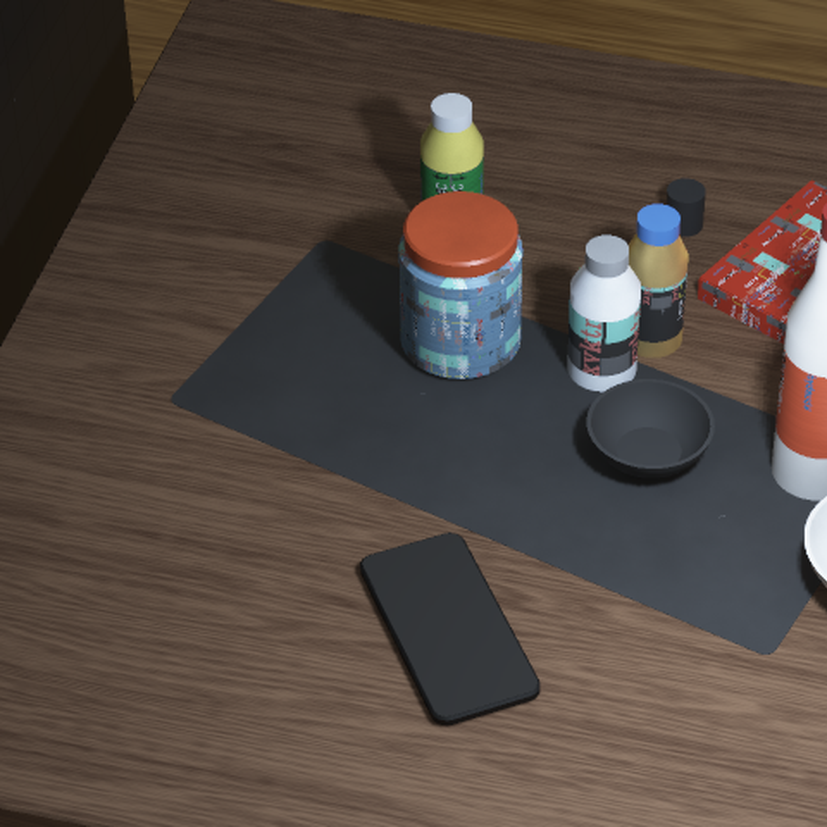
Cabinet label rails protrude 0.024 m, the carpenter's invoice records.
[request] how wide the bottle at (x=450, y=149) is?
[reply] 0.04 m
